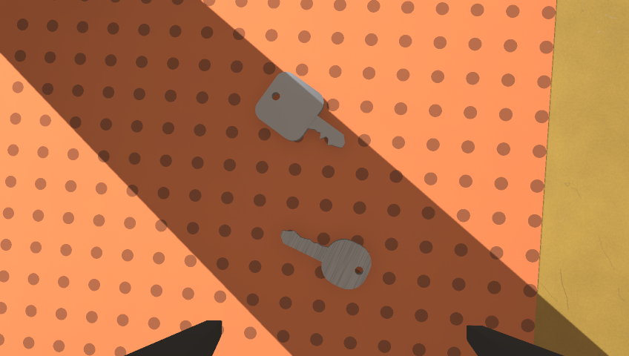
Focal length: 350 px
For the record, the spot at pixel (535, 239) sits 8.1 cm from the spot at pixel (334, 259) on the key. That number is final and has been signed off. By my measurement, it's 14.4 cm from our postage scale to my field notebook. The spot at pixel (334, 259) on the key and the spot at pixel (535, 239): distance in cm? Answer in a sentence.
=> Measured point to point, the spot at pixel (334, 259) on the key and the spot at pixel (535, 239) are 8.1 cm apart.
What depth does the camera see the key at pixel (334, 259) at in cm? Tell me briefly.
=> The key at pixel (334, 259) sits 14.1 cm from the camera.
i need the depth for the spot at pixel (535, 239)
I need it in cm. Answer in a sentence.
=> In camera coordinates, the spot at pixel (535, 239) has a depth of 13.9 cm.
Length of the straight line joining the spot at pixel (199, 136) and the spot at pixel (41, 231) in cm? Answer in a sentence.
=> Taking depth into account, the spot at pixel (199, 136) and the spot at pixel (41, 231) are 8.2 cm apart.
